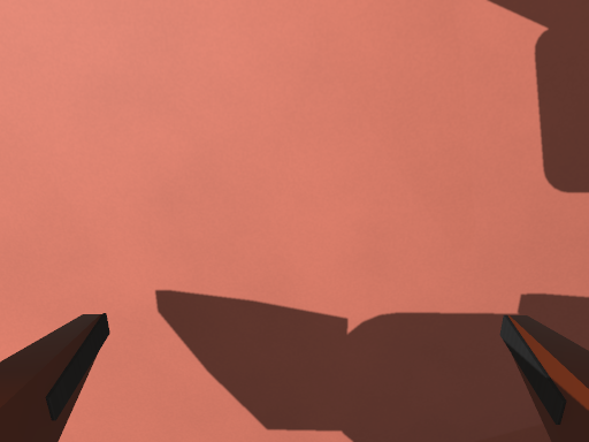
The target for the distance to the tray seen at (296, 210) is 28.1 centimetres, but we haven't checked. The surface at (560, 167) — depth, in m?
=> Around 0.115 metres.
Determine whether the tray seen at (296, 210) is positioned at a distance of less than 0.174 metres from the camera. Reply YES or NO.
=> YES.
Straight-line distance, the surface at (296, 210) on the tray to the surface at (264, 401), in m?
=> Around 0.062 metres.
